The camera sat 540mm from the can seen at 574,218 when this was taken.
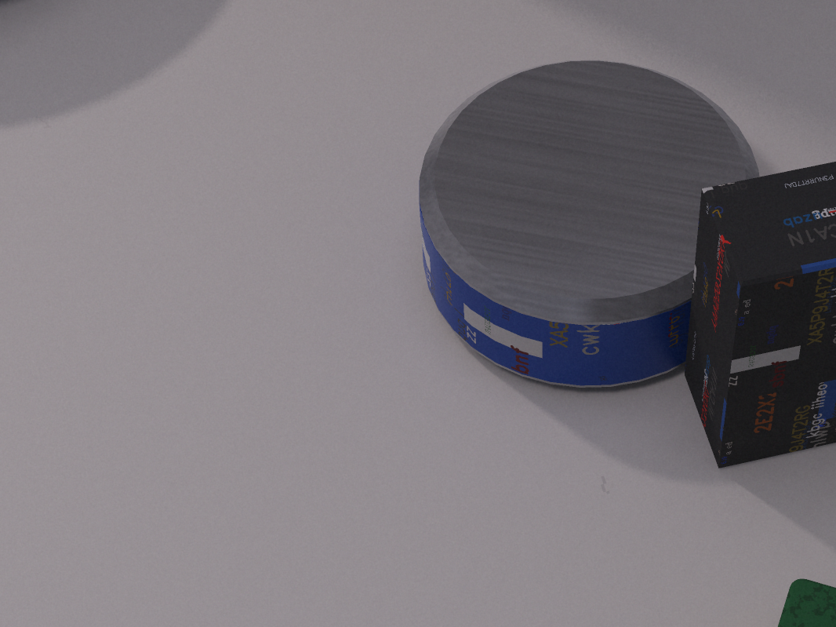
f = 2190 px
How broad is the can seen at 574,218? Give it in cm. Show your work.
Depth: about 54.0 cm (your figure)
Opposite edges: (424, 158), (694, 265)
Span in the image = sqrt((694 - 424)^2 + (265 - 158)^2) = 290 px
Real span = depth * span in the image / focal length = 54.0 * 290 / 2190 = 7.2 cm
